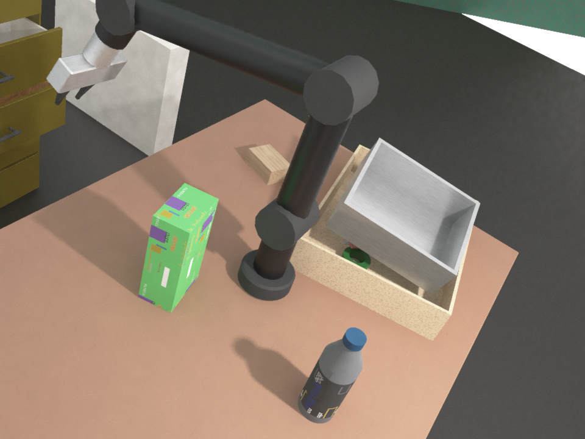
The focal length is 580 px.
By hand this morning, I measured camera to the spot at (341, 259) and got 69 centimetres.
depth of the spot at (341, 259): 69 centimetres
